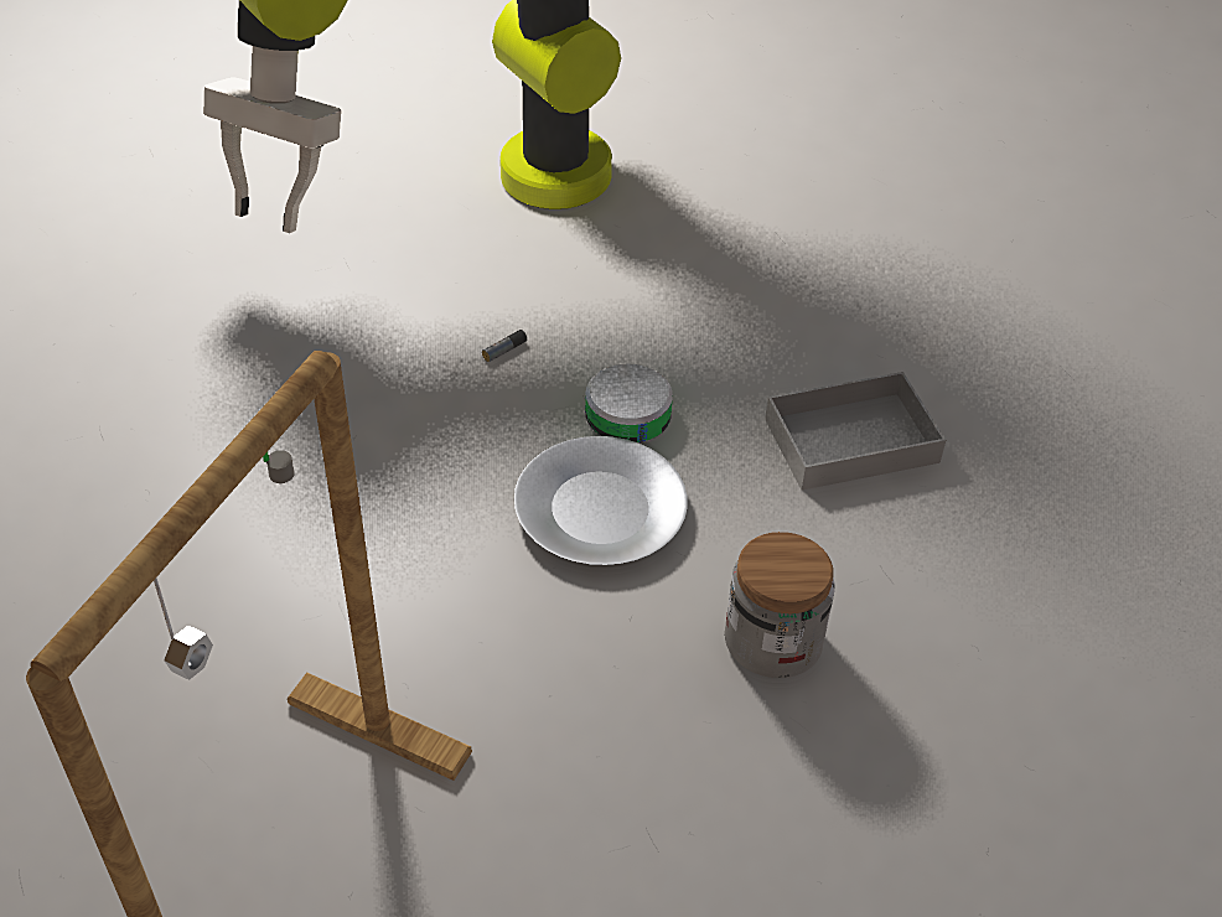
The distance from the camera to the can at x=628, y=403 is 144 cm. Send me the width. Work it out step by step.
Depth = 144.0 cm (from the question)
Opposite edges: (585, 393), (670, 410)
Apparent span = √((670 − 585)² + (410 − 393)²) = 87 px
Focal length ≈ 1500 px
Real span = depth × apparent span ÷ focal length = 144.0 × 87 ÷ 1500 = 8.4 cm
